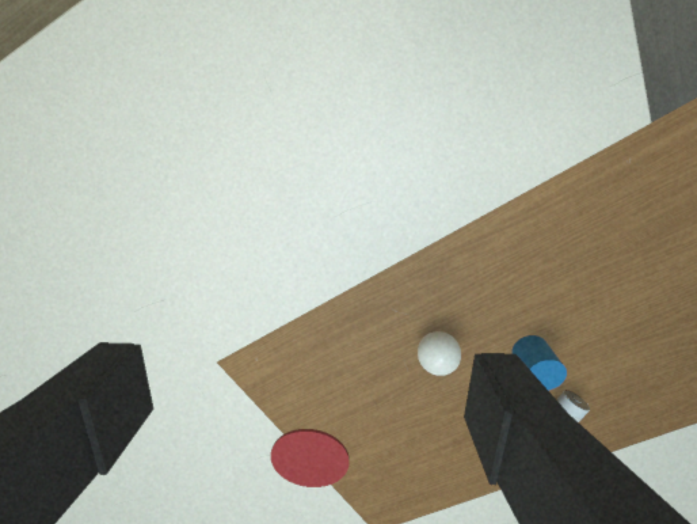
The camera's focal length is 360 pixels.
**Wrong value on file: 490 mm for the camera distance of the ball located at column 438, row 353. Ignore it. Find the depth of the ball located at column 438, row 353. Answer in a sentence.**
The depth is 314 mm.

